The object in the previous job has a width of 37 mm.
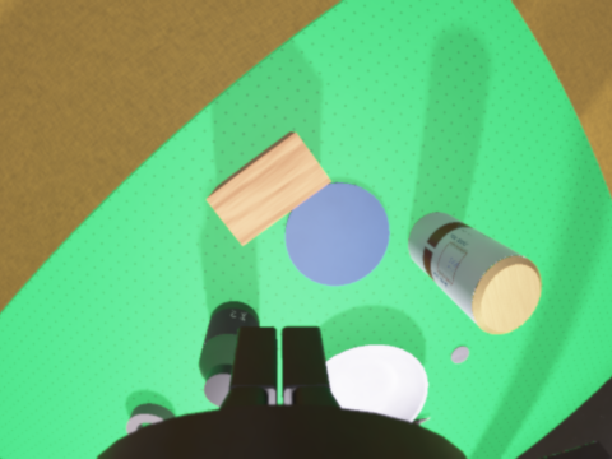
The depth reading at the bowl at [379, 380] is 391 mm.
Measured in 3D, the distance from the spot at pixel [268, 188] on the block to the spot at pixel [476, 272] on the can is 145 mm.
